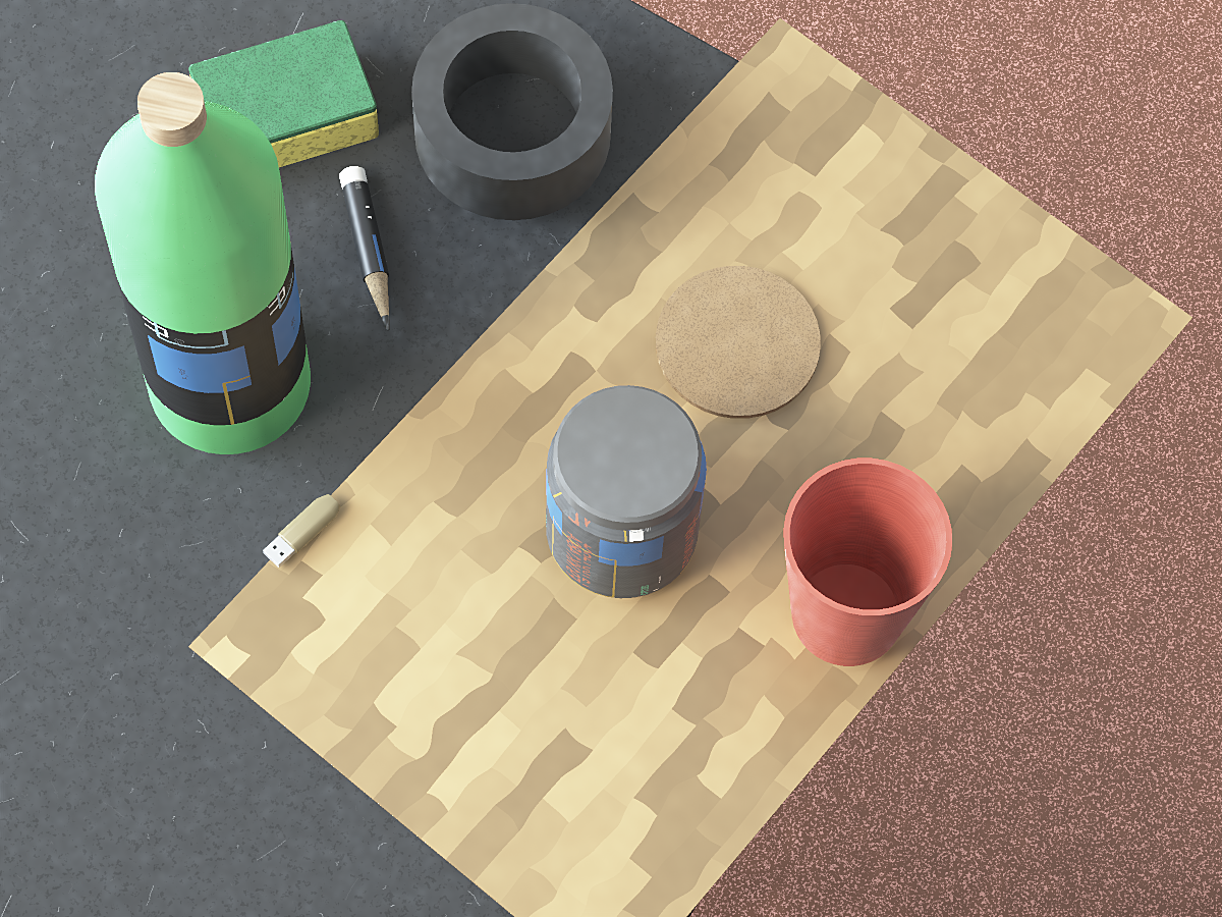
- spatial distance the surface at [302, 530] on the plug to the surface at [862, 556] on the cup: 0.3 metres
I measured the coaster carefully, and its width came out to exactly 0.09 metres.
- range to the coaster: 1.76 metres
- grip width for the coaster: 0.09 metres
